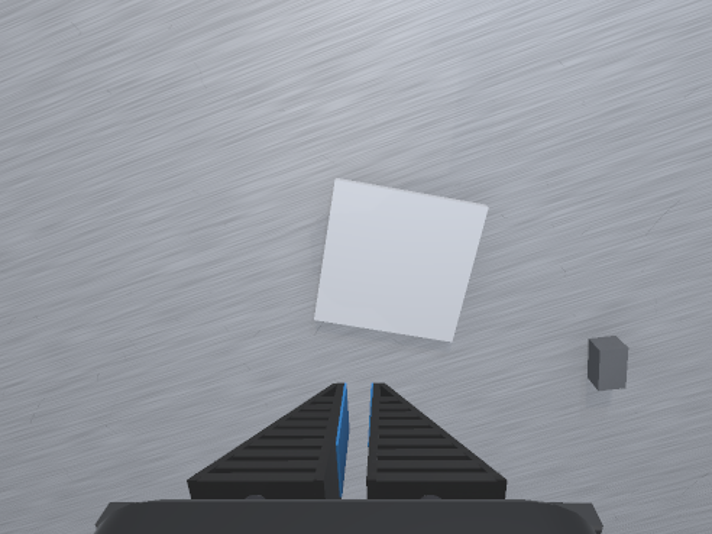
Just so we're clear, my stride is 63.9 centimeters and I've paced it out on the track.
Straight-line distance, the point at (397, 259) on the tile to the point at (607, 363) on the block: 16.2 centimeters.
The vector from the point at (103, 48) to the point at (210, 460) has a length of 29.9 centimeters.
